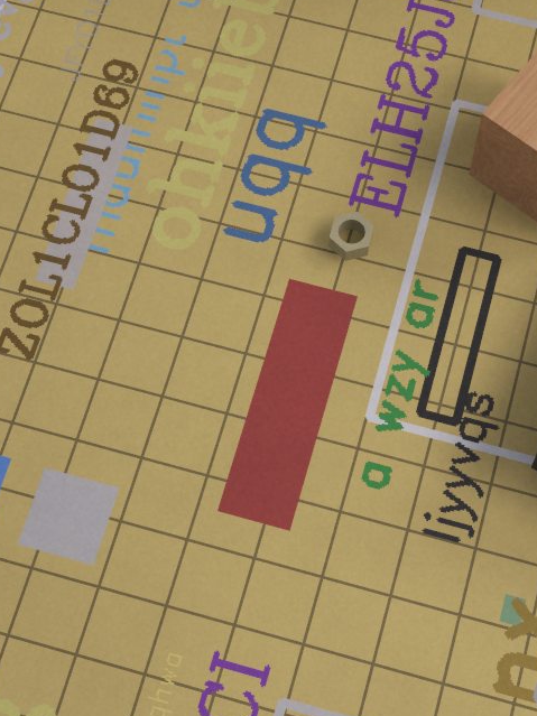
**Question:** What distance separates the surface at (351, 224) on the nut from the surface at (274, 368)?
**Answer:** Around 6.8 cm

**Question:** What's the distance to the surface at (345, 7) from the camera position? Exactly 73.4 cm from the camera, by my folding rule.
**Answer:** 73.4 cm

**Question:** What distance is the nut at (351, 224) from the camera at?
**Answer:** Around 68.9 cm

